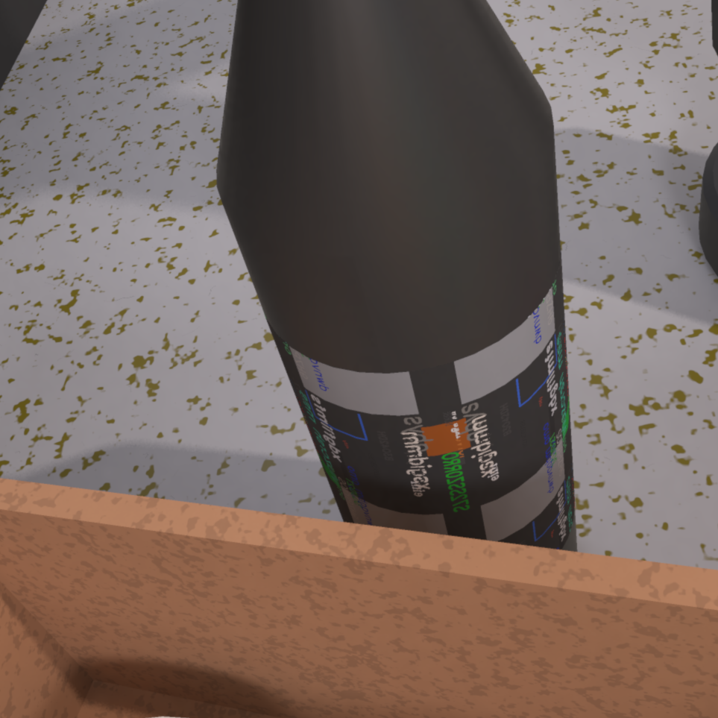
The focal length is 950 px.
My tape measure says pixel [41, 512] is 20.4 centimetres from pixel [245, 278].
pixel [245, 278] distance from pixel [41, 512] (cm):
20.4
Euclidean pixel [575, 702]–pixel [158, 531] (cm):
9.5
